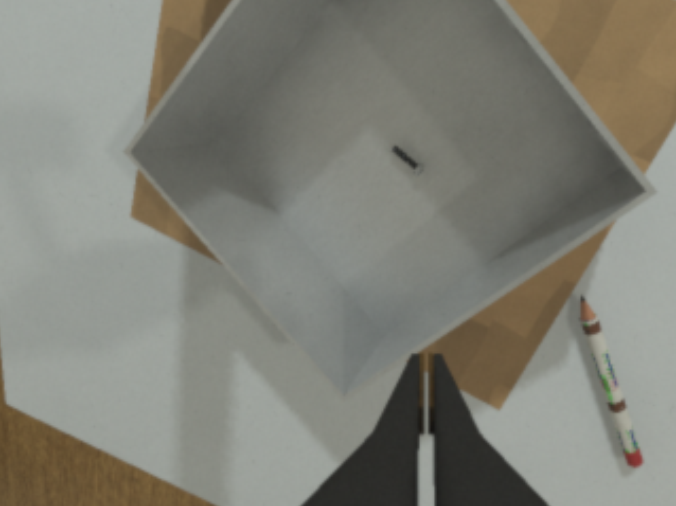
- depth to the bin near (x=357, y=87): 12 inches
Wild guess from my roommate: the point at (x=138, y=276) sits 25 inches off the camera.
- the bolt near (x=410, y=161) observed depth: 11 inches
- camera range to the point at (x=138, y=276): 17 inches
